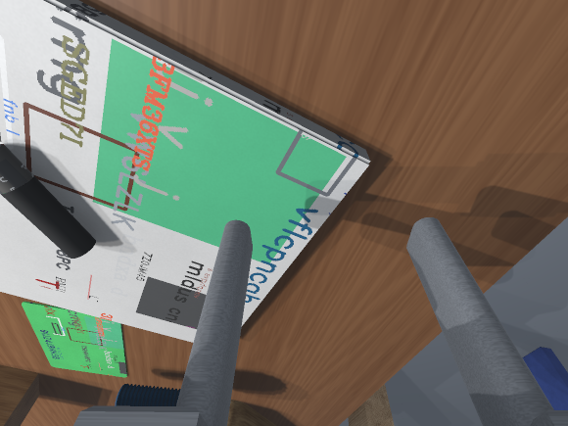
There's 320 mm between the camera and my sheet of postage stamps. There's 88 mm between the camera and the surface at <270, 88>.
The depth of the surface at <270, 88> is 88 mm.
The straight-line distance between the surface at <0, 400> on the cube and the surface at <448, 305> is 299 mm.
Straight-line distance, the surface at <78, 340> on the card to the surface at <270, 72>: 209 mm.
